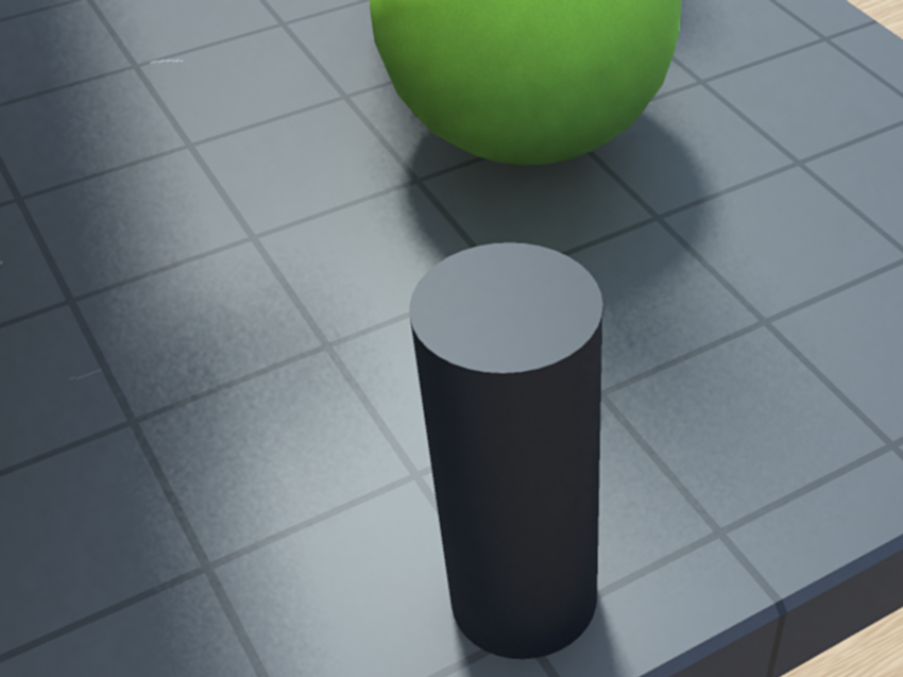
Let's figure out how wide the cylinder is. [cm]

2.7 cm.

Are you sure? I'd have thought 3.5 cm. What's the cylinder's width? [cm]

2.7 cm.

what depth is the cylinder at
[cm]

18 cm.

